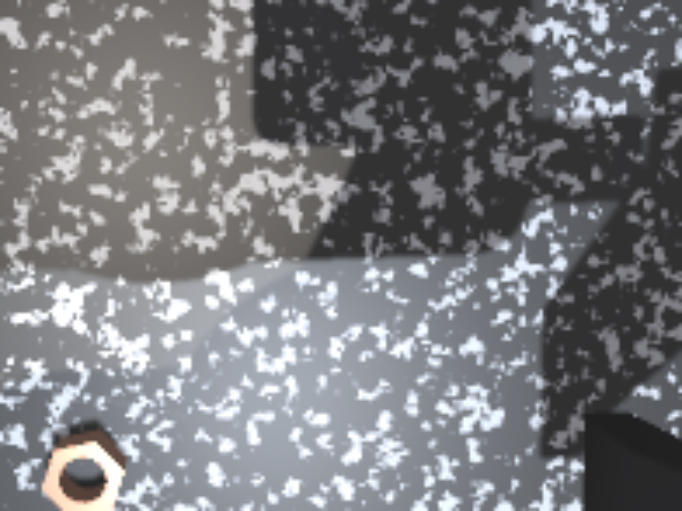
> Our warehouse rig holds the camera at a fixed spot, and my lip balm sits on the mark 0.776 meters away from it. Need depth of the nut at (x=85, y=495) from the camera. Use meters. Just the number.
0.169
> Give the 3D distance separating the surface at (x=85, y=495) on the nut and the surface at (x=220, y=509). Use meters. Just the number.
0.025
